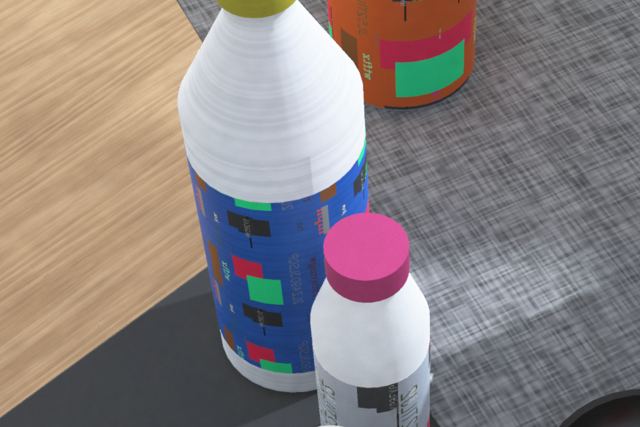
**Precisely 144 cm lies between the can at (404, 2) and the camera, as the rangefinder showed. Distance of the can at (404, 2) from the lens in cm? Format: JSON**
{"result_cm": 144}

